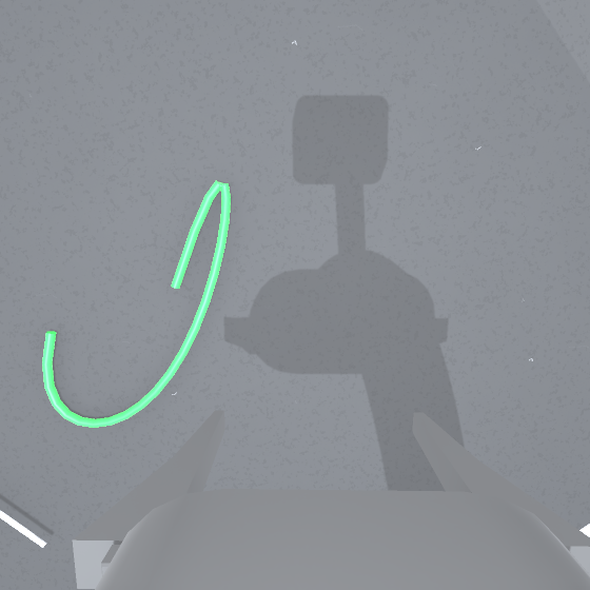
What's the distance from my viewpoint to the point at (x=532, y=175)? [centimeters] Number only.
21.5
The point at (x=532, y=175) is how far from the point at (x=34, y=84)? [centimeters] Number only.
29.7
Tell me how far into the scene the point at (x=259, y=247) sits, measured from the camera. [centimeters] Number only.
22
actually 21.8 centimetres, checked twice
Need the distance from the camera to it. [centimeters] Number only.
21.8
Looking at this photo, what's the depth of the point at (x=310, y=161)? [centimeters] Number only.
21.1
